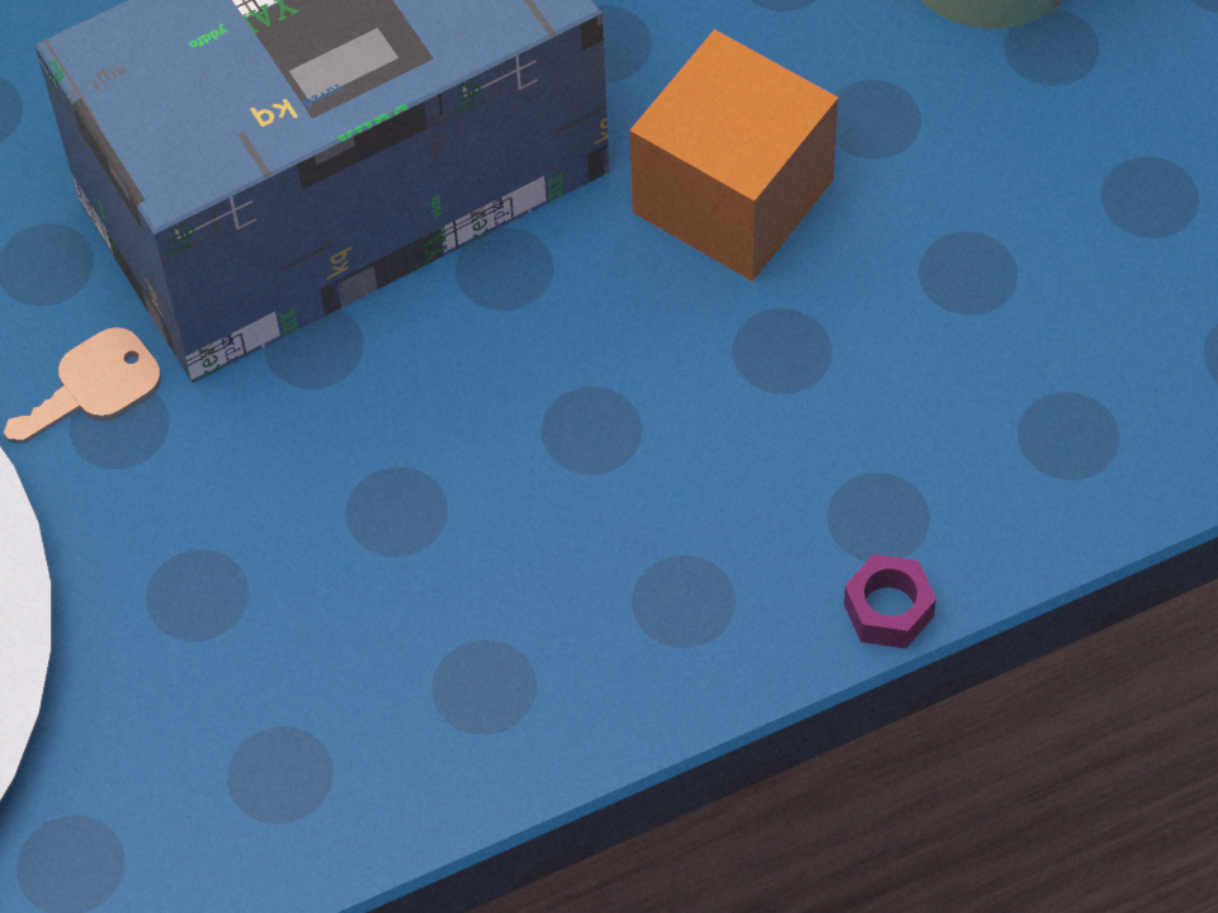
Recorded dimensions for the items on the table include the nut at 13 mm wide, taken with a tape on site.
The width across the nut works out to 13 mm.
